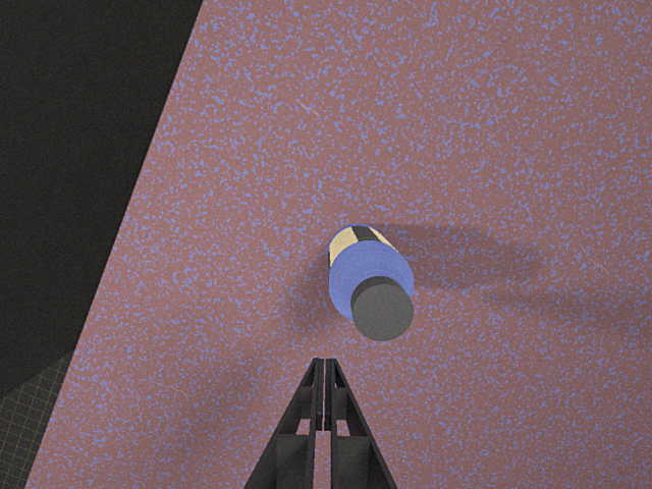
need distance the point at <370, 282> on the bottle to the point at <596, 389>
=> Approximately 31.8 centimeters.
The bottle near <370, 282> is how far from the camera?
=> Approximately 15 centimeters.
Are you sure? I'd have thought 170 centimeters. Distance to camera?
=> Approximately 15 centimeters.
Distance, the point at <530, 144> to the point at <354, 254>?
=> Approximately 19.4 centimeters.
